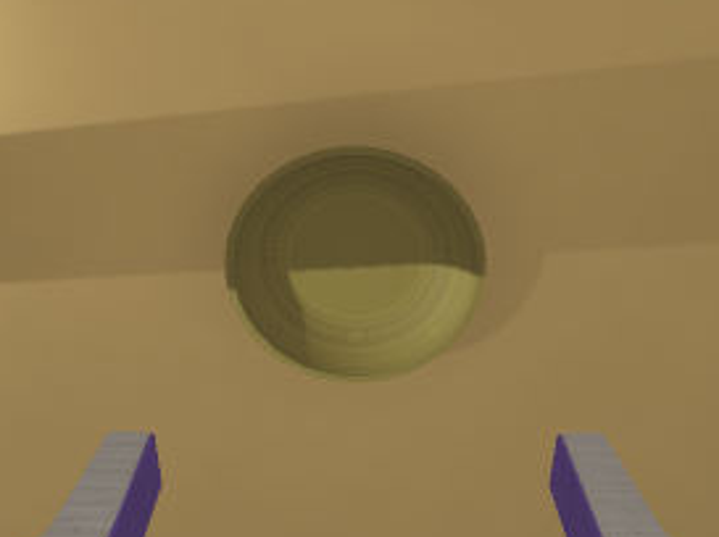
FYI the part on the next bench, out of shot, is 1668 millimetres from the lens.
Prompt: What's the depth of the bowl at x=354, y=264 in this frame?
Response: Approximately 280 millimetres.

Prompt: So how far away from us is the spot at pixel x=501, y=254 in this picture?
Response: 282 millimetres or so.

